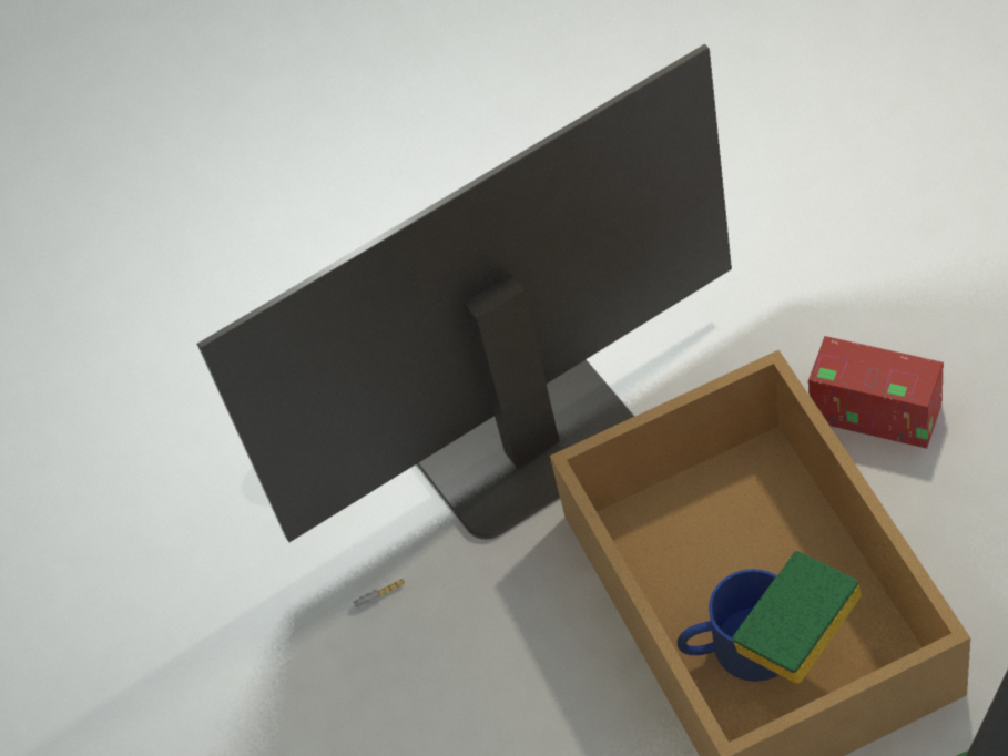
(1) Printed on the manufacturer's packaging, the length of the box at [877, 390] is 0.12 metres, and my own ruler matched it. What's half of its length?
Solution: 0.06 metres
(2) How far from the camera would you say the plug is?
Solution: 1.98 metres
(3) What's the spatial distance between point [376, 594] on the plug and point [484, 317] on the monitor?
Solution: 0.29 metres
